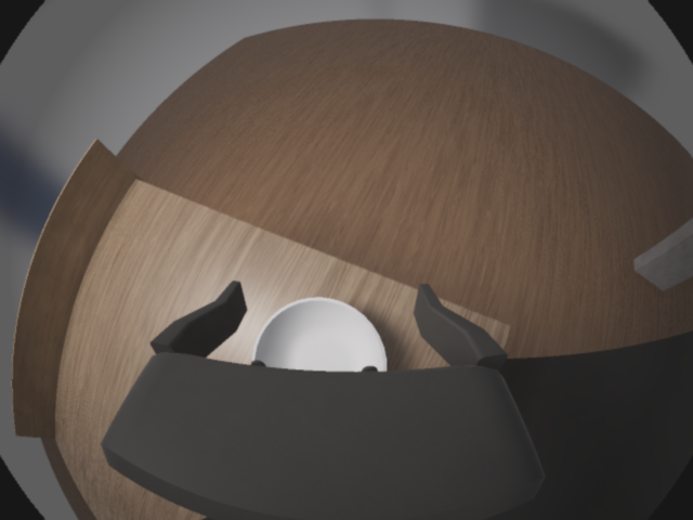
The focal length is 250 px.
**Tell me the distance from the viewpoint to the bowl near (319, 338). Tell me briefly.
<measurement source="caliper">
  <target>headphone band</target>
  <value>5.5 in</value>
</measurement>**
Roughly 10 in from the viewpoint.

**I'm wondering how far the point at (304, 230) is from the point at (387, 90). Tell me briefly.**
About 52 in, straight-line.

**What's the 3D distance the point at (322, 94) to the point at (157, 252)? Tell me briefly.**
My estimate is 74 in.

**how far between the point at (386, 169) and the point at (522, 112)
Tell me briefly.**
Estimated: 51 in.

